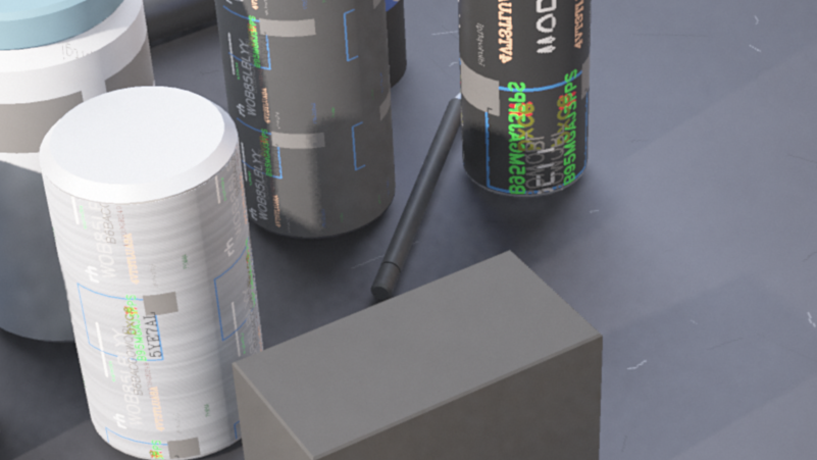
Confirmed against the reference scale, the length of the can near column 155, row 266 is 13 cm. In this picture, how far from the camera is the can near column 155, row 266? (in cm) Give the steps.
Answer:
Real size = 13.0 cm (as stated)
Edge pixels: (126, 89), (200, 456)
Apparent size = sqrt((200 - 126)^2 + (456 - 89)^2) = 374 px
Focal length: about 1920 px
Depth = focal length * real size / apparent size = 1920 * 13.0 / 374 = 66.7 cm
